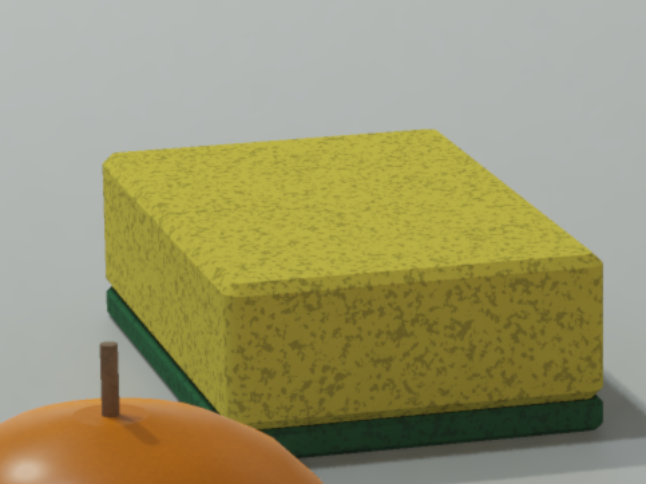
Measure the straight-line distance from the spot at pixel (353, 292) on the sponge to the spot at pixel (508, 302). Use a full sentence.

The segment joining the spot at pixel (353, 292) on the sponge and the spot at pixel (508, 302) has a length of 3 centimeters.

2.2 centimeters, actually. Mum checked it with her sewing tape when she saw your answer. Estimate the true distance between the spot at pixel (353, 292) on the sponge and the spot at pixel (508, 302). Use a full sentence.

As the crow flies, the spot at pixel (353, 292) on the sponge to the spot at pixel (508, 302) is 2.2 centimeters.

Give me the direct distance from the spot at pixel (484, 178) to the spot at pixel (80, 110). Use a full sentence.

The distance from the spot at pixel (484, 178) to the spot at pixel (80, 110) is 17.4 centimeters.

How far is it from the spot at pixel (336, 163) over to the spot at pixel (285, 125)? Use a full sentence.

The distance from the spot at pixel (336, 163) to the spot at pixel (285, 125) is 13.6 centimeters.

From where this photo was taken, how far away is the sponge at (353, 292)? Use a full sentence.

Relative to the camera, the sponge at (353, 292) sits at a depth of 60.8 centimeters.

